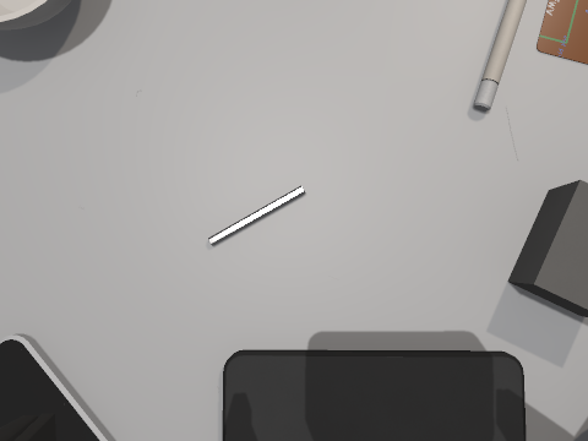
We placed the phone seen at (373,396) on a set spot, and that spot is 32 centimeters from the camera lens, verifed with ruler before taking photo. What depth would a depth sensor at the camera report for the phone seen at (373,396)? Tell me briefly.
The camera is 32 centimeters from the phone seen at (373,396).
